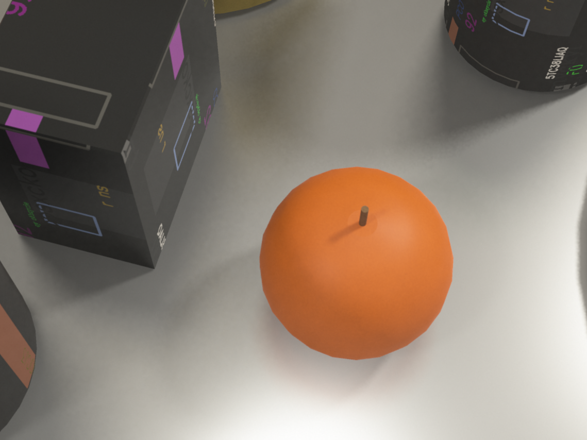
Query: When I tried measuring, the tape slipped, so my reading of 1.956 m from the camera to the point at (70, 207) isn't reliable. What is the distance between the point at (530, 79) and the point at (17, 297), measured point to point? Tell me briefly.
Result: Approximately 0.225 m.
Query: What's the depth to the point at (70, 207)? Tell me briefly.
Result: Maybe 0.351 m.
